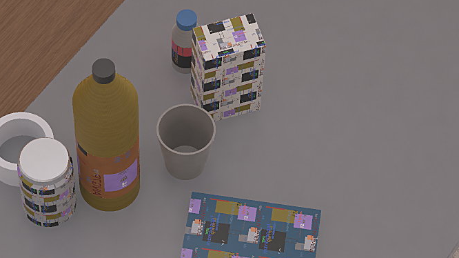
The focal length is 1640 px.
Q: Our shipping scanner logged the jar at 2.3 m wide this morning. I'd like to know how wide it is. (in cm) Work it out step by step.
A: 2.3 m can't be right, so I'll go by the picture.
Distance from the camera ≈ 225.8 cm
Edge pixels: (19, 184), (74, 179)
Apparent span = sqrt((74 - 19)^2 + (184 - 179)^2) = 55 px
Physical span = distance from the camera * apparent span / focal length = 225.8 * 55 / 1640 = 7.6 cm
